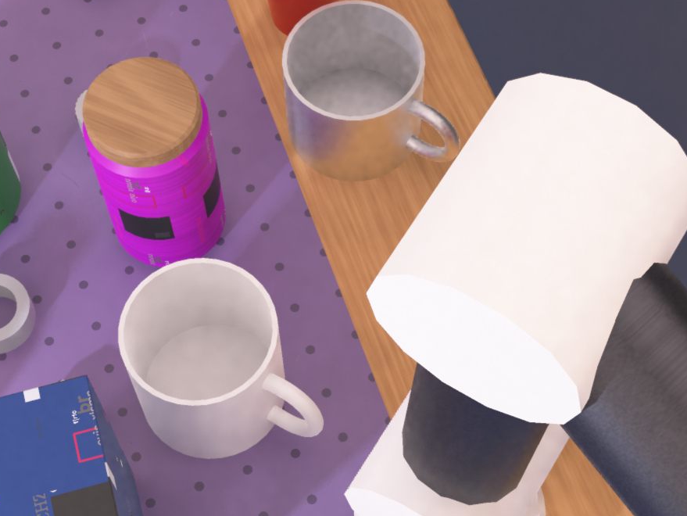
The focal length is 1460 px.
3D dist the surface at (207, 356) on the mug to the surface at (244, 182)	12.9 centimetres
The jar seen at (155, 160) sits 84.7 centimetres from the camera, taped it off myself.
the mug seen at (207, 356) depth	94.2 centimetres
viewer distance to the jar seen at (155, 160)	84.7 centimetres
